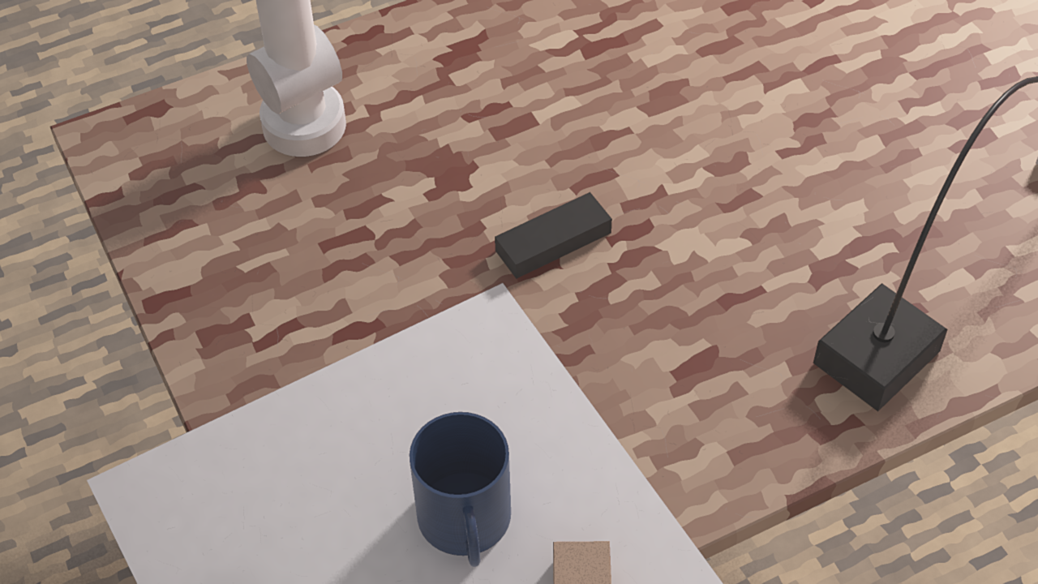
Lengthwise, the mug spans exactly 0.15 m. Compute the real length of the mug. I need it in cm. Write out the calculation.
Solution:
Actual size = 15.0 cm, as given
Answer: 15.0 cm
